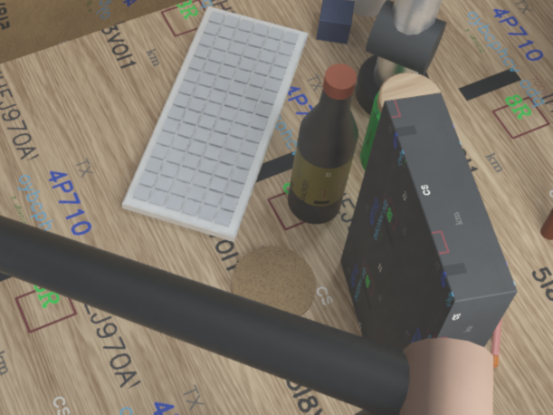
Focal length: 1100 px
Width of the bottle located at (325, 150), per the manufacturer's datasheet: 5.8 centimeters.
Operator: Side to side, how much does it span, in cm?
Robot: 5.8 centimeters.
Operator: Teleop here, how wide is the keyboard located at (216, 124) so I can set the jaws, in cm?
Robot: 13 centimeters.
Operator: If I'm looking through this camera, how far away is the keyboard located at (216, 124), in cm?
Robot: 127.3 centimeters.
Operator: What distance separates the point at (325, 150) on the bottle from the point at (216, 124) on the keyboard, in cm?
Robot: 20.2 centimeters.
